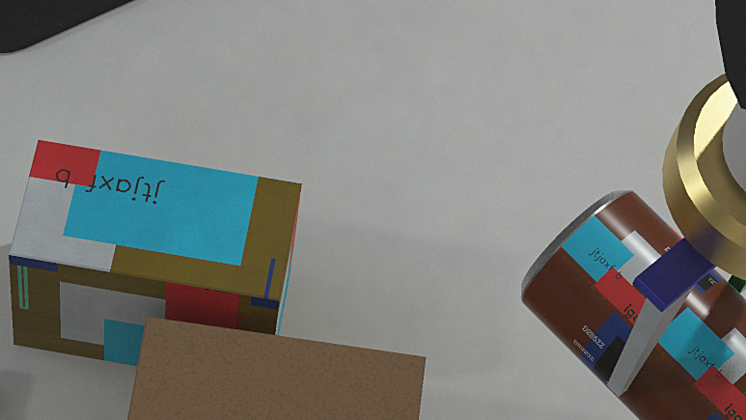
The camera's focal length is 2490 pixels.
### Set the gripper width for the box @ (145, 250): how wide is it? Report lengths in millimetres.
124

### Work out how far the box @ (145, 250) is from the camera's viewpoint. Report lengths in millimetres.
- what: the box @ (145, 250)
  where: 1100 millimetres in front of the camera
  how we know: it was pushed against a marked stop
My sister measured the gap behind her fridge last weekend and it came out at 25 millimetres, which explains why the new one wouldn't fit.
1100

